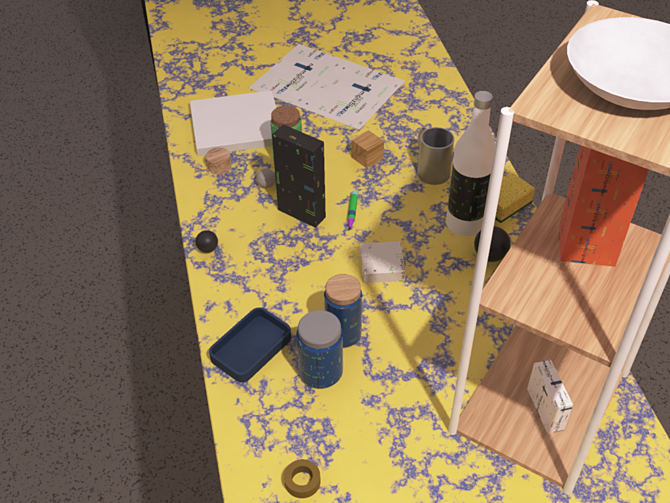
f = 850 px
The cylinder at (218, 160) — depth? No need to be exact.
roughly 175 cm
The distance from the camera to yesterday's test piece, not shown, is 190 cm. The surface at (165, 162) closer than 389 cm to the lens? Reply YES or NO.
YES
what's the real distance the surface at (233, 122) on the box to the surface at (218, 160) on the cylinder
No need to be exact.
roughly 14 cm
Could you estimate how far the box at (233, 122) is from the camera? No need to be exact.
roughly 185 cm
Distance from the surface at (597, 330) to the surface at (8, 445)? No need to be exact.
roughly 184 cm
